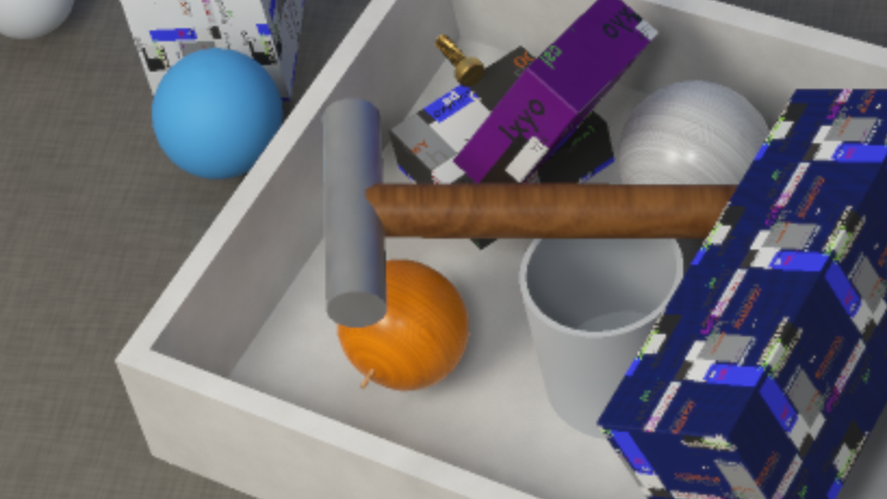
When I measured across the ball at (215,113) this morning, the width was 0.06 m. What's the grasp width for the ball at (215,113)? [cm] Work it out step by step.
Real span: about 6.0 cm (your figure)
Answer: 6.0 cm
